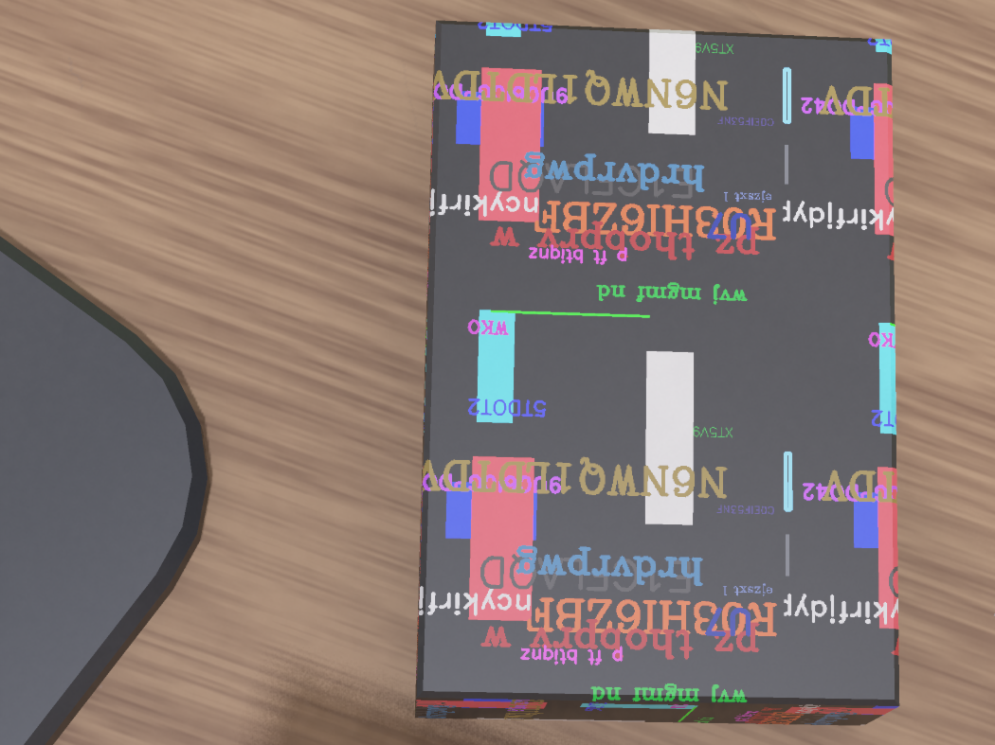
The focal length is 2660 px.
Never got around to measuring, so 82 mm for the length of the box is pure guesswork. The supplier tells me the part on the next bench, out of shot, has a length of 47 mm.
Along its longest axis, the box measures 96 mm.
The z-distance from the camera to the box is 361 mm.
